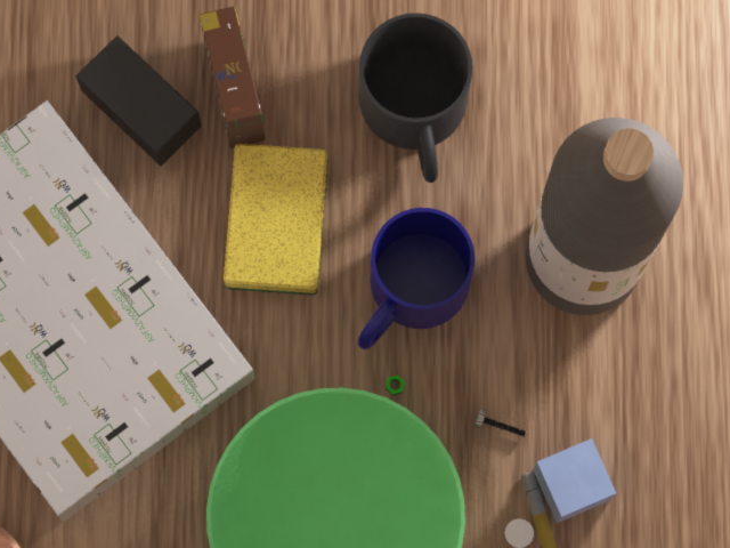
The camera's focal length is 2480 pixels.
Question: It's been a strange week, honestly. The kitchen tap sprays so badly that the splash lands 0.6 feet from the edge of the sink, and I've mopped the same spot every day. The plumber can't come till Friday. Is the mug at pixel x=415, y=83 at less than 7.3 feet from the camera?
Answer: Yes.

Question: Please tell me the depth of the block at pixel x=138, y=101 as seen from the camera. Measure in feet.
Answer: The camera is 6 feet from the block at pixel x=138, y=101.

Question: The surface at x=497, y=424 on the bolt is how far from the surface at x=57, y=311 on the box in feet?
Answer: I get 1.1 feet.

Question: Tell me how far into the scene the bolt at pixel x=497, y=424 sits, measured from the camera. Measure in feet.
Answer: Estimated at 6 feet.

